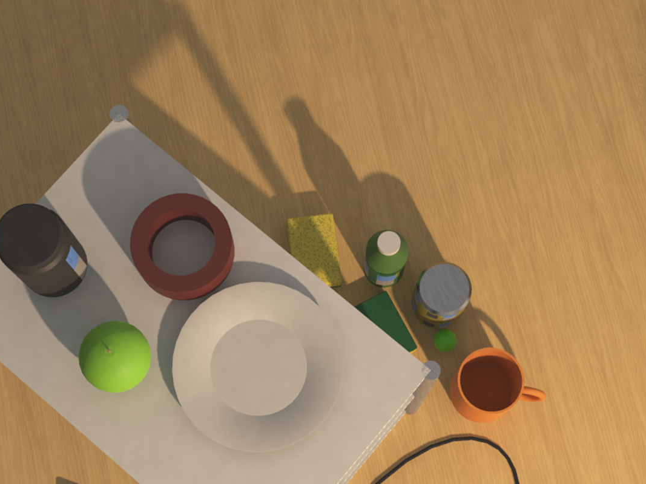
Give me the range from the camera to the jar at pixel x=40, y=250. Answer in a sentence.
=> The range from the camera to the jar at pixel x=40, y=250 is 1.38 meters.
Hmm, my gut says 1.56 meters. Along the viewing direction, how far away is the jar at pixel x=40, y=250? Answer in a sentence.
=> The jar at pixel x=40, y=250 sits 1.38 meters from the camera.
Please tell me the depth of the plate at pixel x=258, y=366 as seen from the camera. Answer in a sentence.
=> In camera coordinates, the plate at pixel x=258, y=366 has a depth of 1.5 meters.
